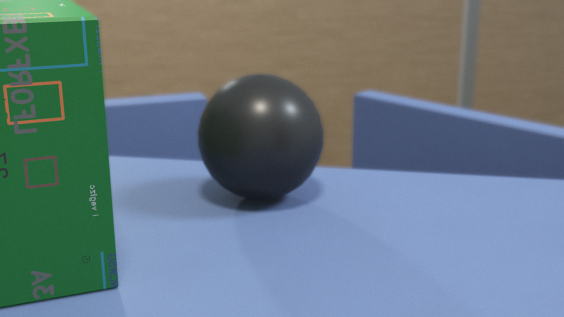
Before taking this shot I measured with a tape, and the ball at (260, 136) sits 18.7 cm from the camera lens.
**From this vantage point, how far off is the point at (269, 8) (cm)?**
Around 339 cm.

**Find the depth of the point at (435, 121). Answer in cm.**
Around 31.2 cm.

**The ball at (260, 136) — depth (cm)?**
18.7 cm.

